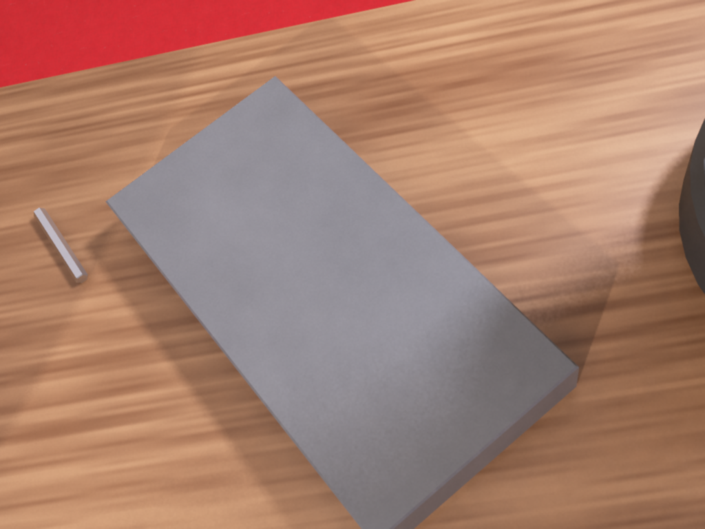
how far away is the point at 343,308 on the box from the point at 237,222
roughly 6 centimeters
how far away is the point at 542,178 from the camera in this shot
roughly 35.6 centimeters
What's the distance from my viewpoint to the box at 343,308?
roughly 32.1 centimeters
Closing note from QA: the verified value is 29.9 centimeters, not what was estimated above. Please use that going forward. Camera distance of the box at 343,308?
29.9 centimeters
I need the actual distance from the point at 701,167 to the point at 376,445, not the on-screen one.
roughly 14.1 centimeters
